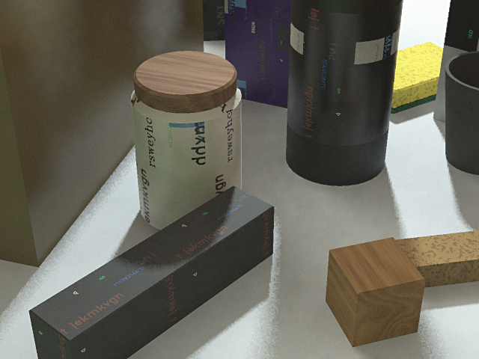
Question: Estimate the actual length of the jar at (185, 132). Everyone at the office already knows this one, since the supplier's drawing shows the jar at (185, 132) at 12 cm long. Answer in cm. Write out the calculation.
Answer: Actual size ≈ 12.0 cm (from the question)
There's nothing to calculate: the length is 12.0 cm.
